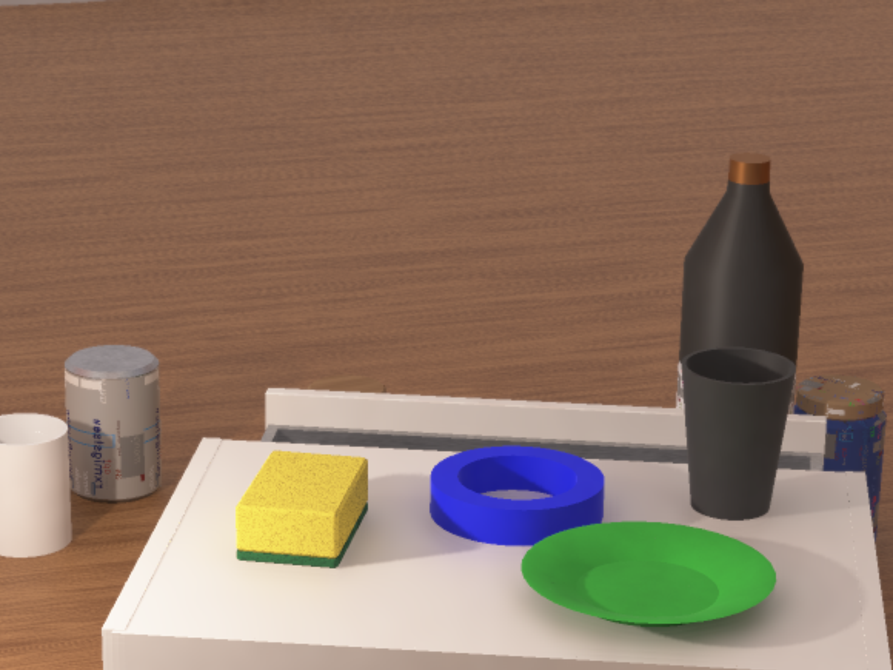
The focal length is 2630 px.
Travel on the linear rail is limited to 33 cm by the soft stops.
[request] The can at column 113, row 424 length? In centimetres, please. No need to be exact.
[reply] It comes to about 12 cm.
